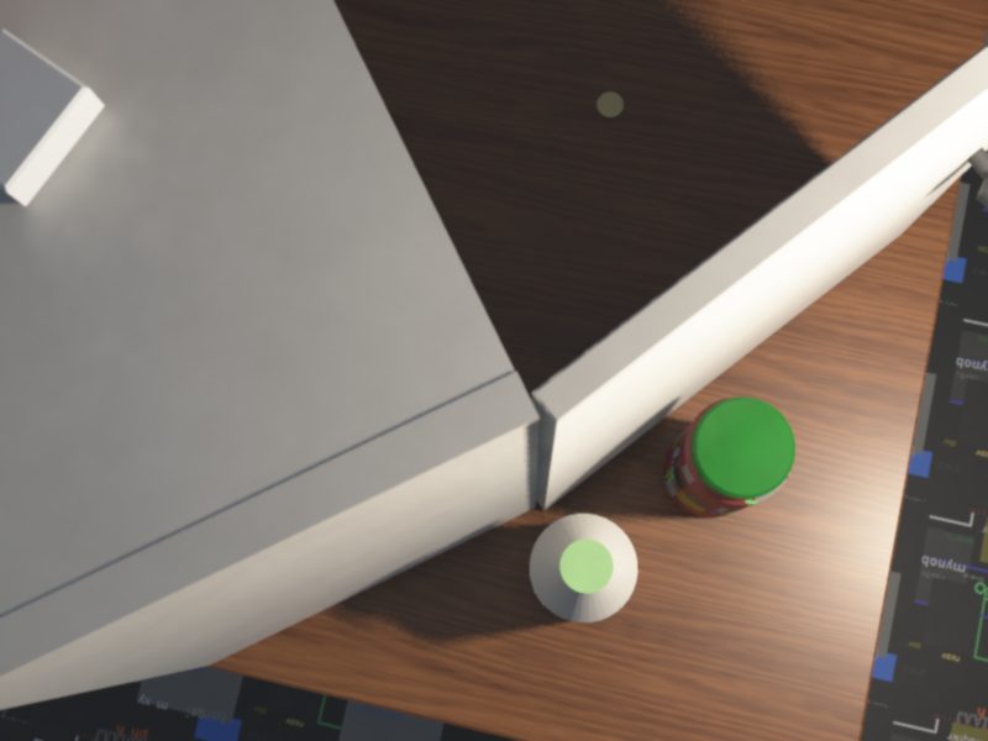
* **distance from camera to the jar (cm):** 76.6
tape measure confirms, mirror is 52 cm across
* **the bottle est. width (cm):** 6.2
